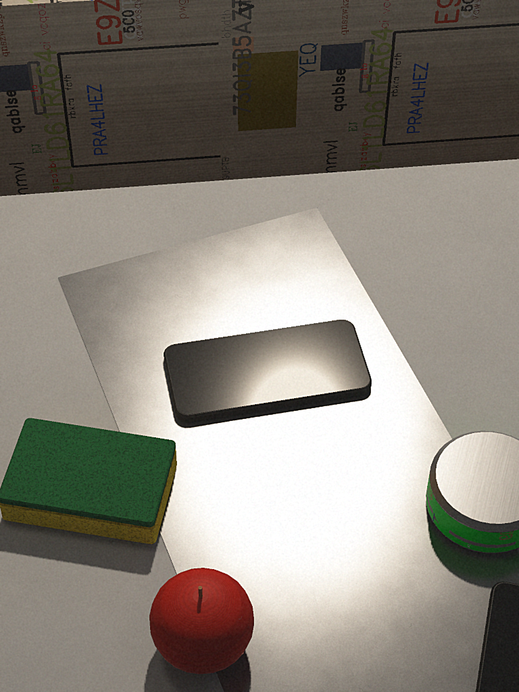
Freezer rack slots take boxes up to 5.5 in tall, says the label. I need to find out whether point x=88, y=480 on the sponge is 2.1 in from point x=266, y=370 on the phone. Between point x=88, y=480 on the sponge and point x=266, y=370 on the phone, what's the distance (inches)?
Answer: 6.7
